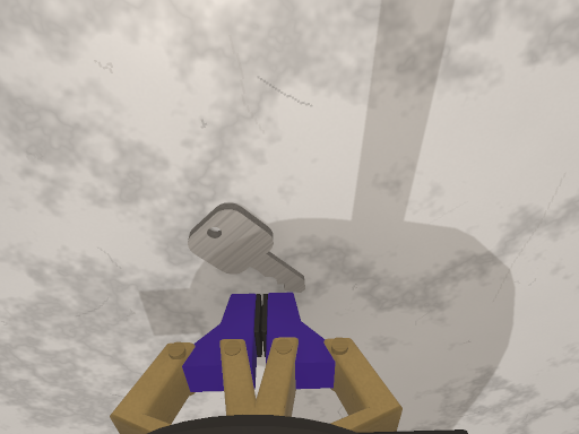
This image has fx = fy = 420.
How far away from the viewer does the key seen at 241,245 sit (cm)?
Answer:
11.7 cm
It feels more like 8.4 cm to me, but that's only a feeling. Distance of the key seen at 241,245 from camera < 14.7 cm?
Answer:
yes
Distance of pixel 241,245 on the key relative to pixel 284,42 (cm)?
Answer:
5.5 cm
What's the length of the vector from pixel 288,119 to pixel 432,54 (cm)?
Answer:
3.5 cm
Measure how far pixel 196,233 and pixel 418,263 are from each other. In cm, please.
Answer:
6.9 cm
